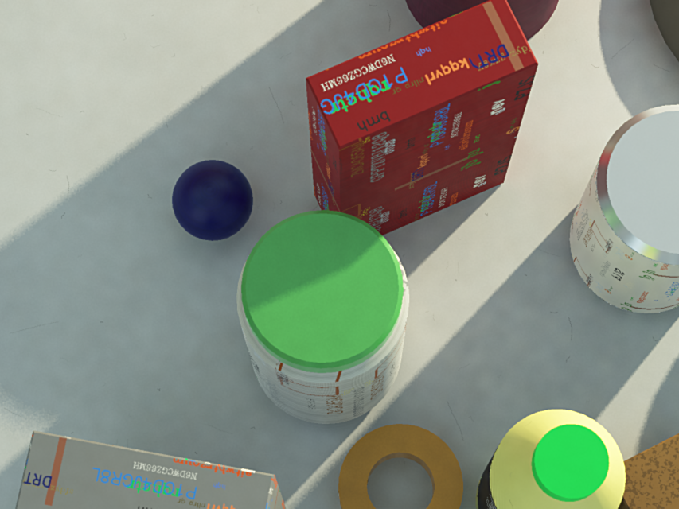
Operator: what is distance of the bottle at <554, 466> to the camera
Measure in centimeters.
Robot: Approximately 72.7 centimetres
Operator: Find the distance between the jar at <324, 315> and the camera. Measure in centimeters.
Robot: Approximately 75.6 centimetres
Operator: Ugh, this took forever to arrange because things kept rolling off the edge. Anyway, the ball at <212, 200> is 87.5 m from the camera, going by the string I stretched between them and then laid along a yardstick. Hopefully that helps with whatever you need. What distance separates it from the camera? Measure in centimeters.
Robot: It looks closer to 87.5 centimetres, so I'd double-check that 87.5 m.
